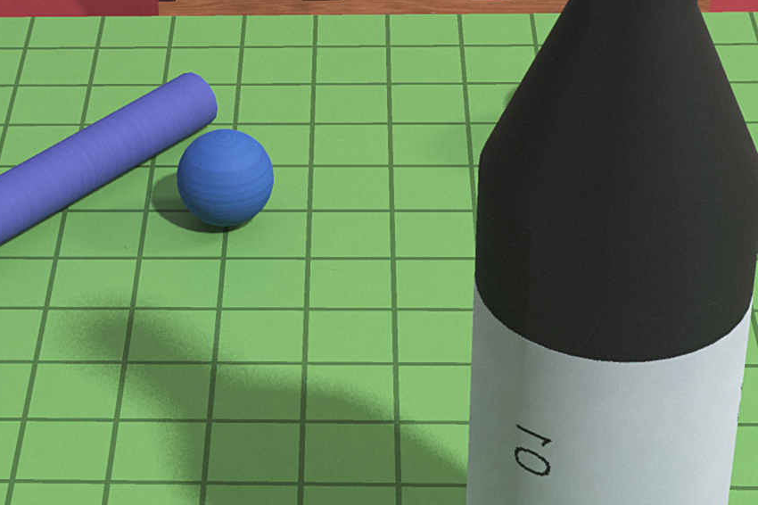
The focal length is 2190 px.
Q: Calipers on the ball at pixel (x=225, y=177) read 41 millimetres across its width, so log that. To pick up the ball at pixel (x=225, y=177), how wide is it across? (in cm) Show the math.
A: True span ≈ 4.1 cm (as stated)
No estimate is needed, so the answer is 4.1 cm.
